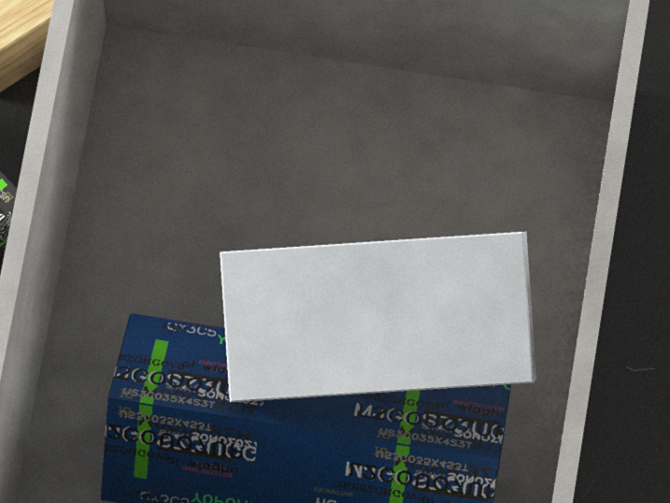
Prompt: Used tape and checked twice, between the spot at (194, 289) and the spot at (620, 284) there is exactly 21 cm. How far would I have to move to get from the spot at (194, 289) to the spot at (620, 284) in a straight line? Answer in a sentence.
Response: In the real scene, the spot at (194, 289) and the spot at (620, 284) are separated by 21 cm, point to point.

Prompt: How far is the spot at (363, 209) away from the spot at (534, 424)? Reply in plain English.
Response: Straight-line distance, the spot at (363, 209) to the spot at (534, 424): 14 cm.

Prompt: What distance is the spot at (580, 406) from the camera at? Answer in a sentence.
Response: Along the camera's viewing axis, the spot at (580, 406) is 223 cm out.

